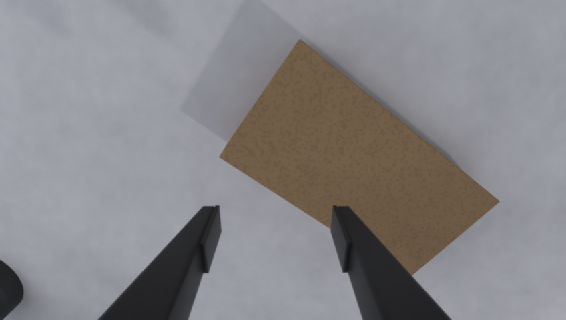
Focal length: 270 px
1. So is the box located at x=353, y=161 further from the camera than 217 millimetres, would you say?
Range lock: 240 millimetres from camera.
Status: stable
Yes.
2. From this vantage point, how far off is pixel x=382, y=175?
It's 245 millimetres away.
